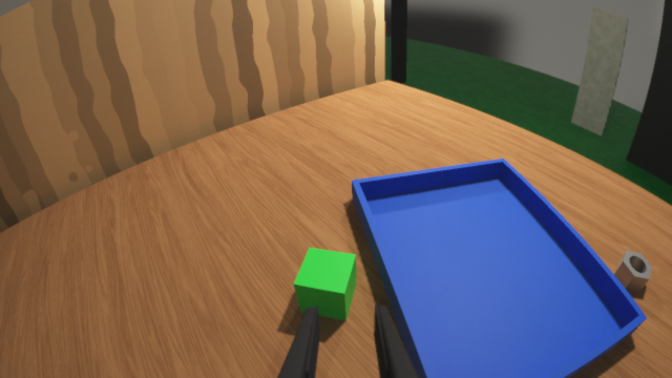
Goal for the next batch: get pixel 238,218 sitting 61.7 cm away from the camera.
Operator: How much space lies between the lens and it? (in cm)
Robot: roughly 35.5 cm
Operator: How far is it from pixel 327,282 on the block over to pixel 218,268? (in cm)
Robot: roughly 12.8 cm
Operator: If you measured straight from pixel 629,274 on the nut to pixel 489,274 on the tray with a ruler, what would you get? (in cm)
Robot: roughly 16.2 cm
